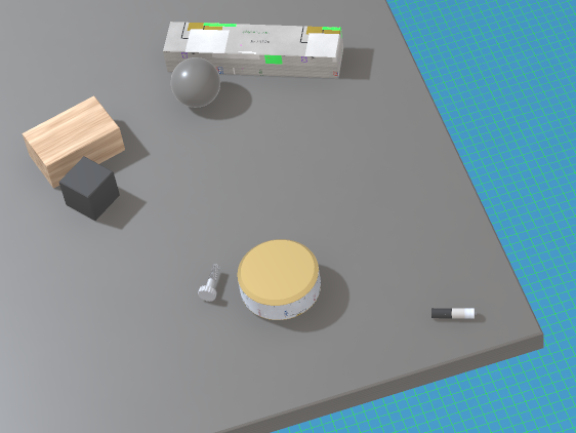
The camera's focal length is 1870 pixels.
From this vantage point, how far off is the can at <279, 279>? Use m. I'd say 1.93 meters.
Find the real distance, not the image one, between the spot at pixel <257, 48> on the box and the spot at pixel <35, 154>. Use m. roughly 0.28 meters
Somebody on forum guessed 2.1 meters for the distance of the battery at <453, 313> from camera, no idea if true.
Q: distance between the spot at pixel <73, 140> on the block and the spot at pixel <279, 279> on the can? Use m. 0.31 meters or so.
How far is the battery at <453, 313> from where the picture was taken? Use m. I'd estimate 1.91 meters.
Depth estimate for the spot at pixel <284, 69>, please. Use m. Close to 2.14 meters.
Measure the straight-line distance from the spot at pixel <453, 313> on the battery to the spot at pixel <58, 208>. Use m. ~0.46 meters
